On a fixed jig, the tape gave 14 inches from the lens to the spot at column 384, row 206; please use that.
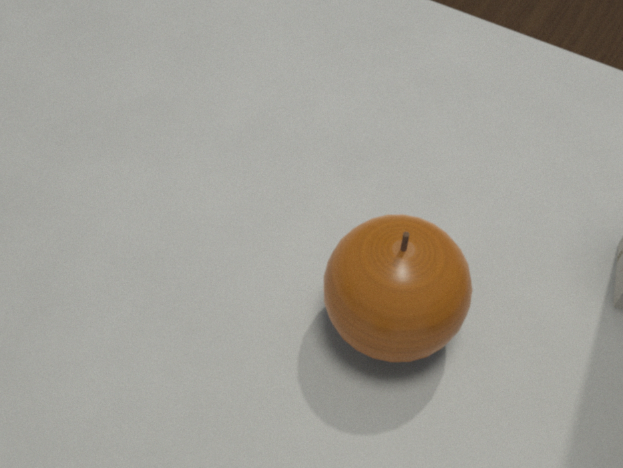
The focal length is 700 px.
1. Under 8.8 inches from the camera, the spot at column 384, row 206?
no
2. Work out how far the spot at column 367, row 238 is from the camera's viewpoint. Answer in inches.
~10.9 inches
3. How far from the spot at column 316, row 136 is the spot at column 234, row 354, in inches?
~5.4 inches
